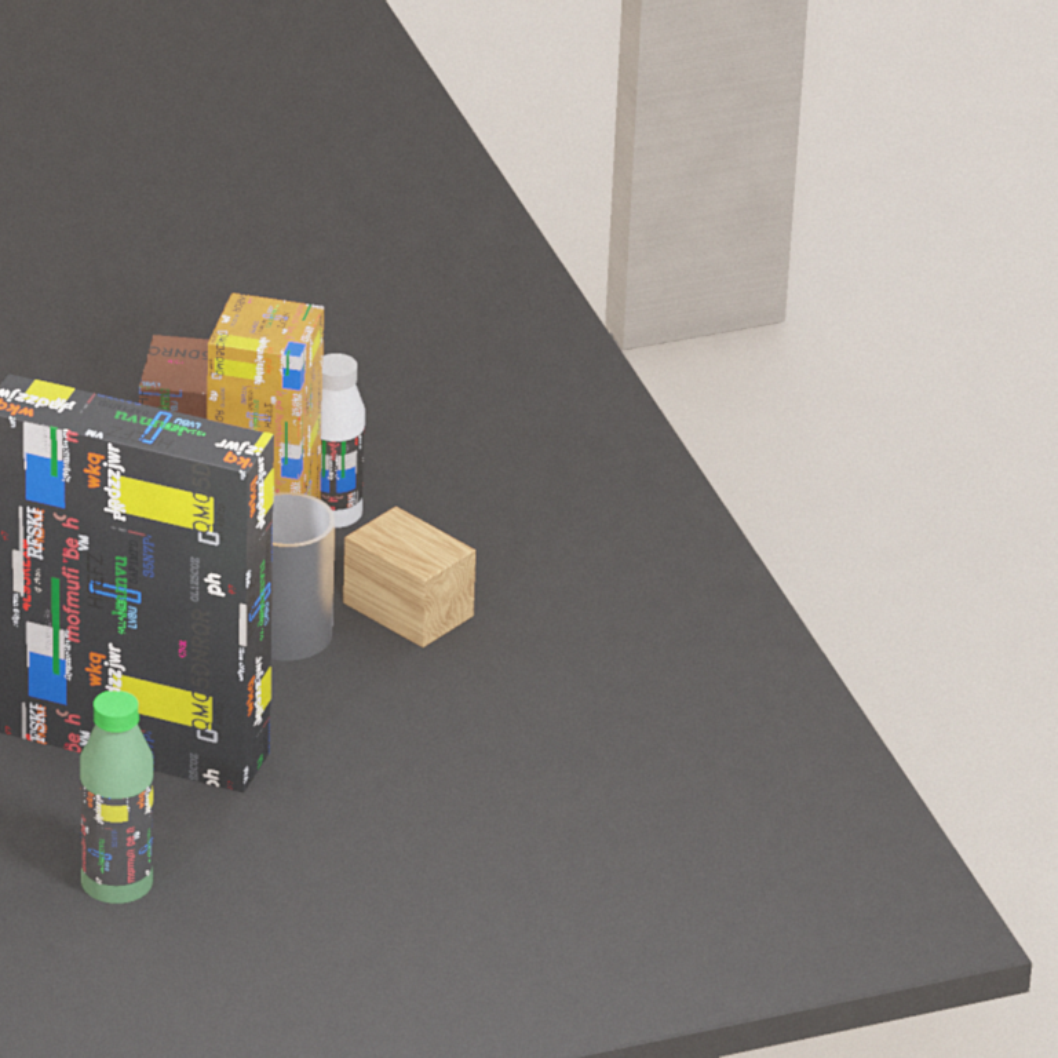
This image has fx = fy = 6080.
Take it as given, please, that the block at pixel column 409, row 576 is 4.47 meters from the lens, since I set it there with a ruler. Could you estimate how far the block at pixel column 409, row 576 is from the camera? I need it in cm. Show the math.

Depth ≈ 447.0 cm (given)
So the depth is 447.0 cm.
